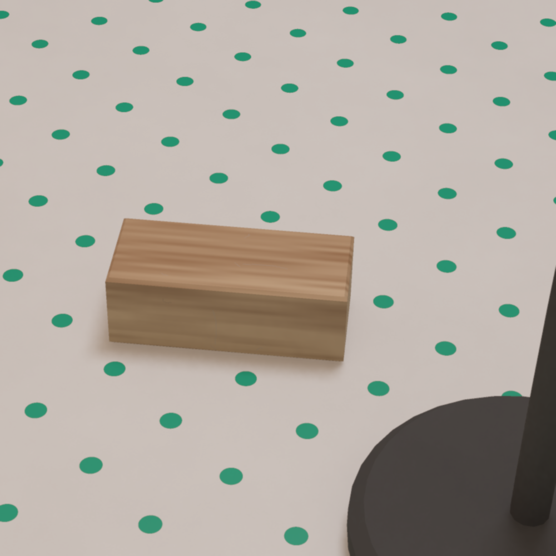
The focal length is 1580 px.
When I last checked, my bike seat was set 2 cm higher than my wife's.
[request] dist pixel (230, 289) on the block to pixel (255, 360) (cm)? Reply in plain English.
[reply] Between pixel (230, 289) on the block and pixel (255, 360), the distance is 3.3 cm.
